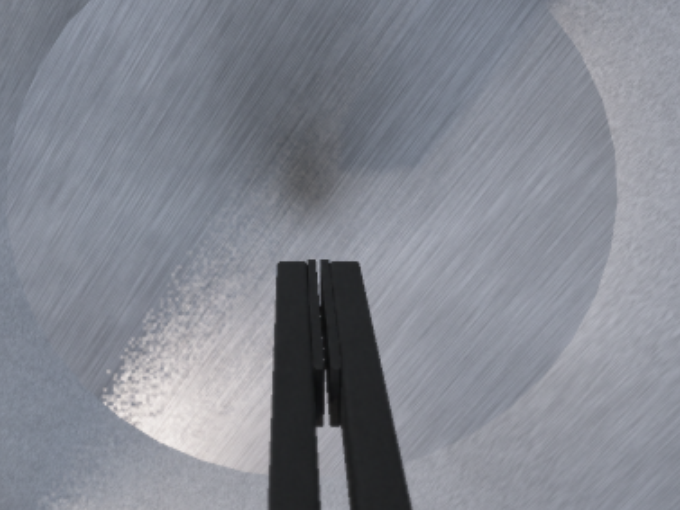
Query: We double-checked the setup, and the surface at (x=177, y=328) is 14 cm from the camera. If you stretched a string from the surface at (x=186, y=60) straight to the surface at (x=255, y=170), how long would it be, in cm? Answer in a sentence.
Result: Going straight from the surface at (x=186, y=60) to the surface at (x=255, y=170) covers 2.4 cm.
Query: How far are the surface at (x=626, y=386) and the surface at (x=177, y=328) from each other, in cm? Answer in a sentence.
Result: A string stretched from the surface at (x=626, y=386) to the surface at (x=177, y=328) would measure 9.2 cm.
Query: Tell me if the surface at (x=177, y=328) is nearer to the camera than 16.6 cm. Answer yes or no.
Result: Yes.
